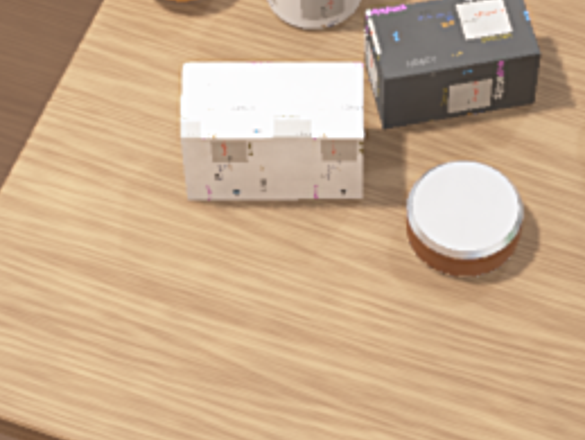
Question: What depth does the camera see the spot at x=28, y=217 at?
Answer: About 1.58 m

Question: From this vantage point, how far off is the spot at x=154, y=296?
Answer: About 1.54 m

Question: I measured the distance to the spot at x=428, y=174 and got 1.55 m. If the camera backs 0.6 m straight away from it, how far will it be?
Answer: 2.15 m

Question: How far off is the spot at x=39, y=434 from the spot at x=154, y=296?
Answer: About 0.13 m

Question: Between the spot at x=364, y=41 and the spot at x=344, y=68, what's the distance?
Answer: About 0.12 m

